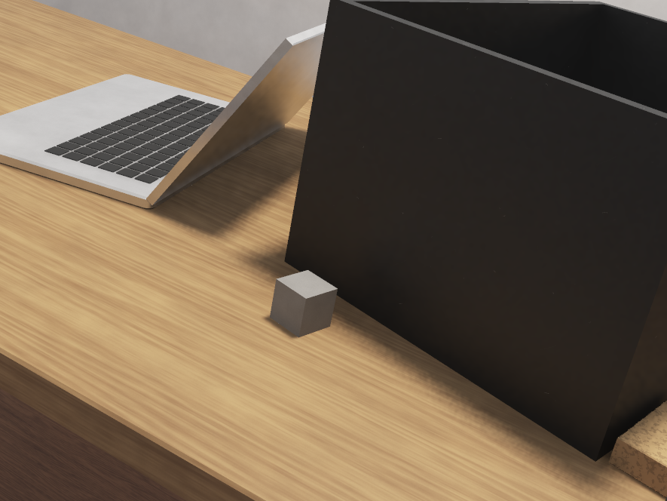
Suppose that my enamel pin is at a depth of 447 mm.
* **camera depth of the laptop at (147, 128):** 948 mm
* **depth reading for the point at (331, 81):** 676 mm
